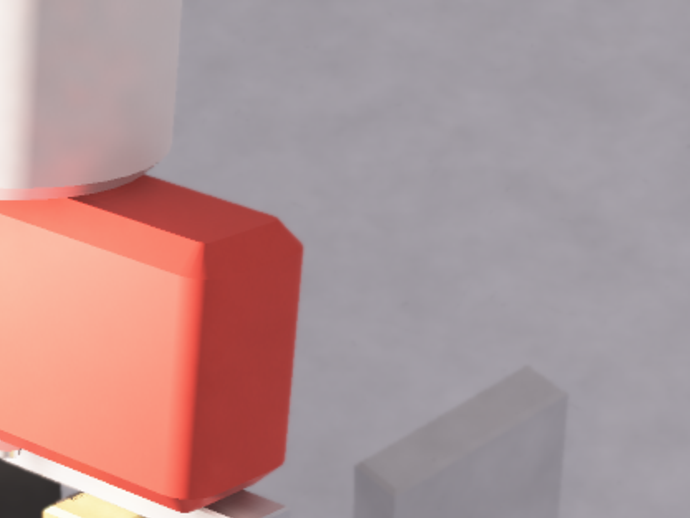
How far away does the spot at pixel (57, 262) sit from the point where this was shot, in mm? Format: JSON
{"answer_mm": 478}
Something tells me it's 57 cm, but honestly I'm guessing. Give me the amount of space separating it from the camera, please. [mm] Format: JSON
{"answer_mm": 478}
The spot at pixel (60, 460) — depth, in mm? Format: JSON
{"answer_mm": 492}
